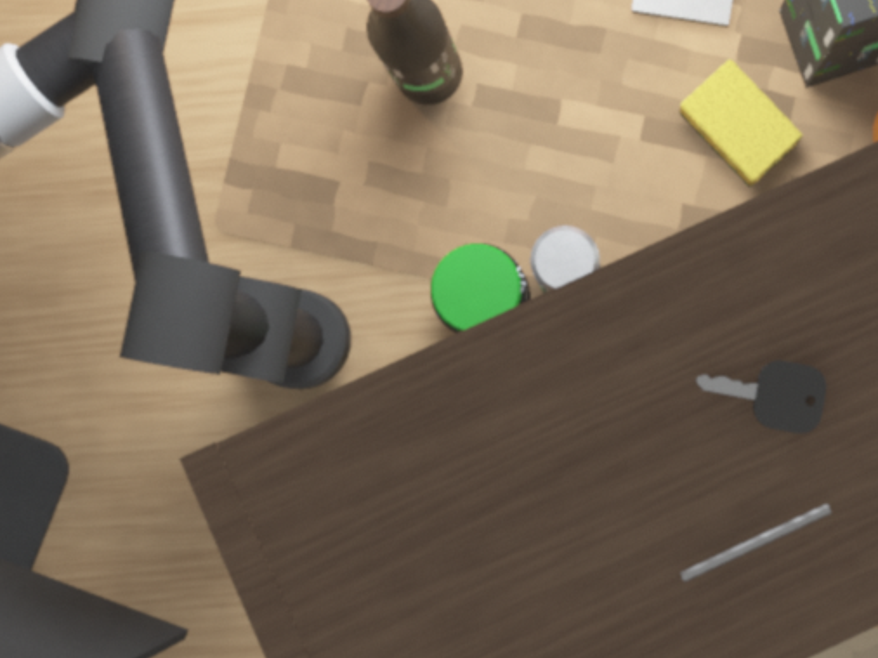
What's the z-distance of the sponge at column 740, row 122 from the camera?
116cm

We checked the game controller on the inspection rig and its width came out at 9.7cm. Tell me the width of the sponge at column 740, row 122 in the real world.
6cm

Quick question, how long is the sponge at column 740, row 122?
9cm

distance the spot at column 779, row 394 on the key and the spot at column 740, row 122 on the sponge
67cm

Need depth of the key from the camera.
52cm

